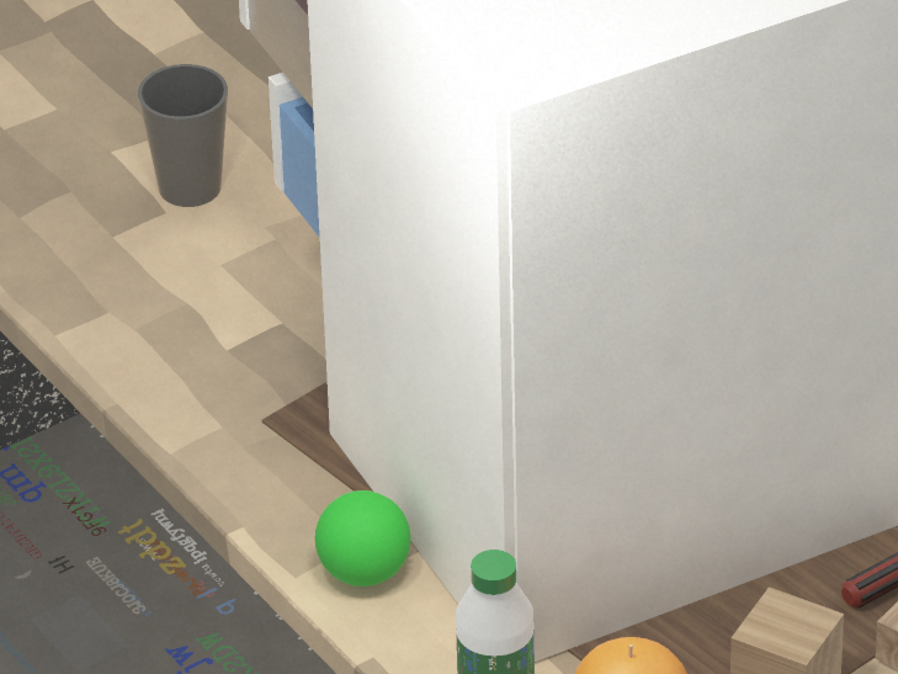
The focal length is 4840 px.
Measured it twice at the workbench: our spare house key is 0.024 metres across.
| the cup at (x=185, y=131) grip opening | 0.06 metres |
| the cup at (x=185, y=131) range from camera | 3.64 metres |
